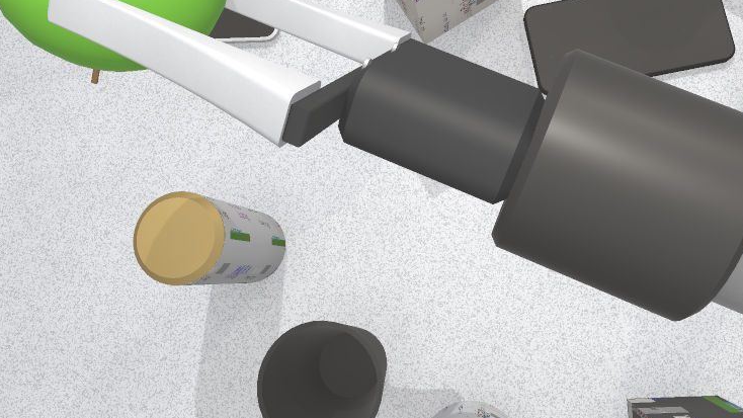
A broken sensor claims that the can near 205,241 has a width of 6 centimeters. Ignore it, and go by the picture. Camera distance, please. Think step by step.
Actual span ≈ 5.0 cm
Endpoints: (209, 197), (209, 283)
Span in the image = 283 - 197 = 86 px
Focal length ≈ 690 px
Distance = focal length × actual span / span in the image = 690 × 5.0 / 86 = 40.1 cm
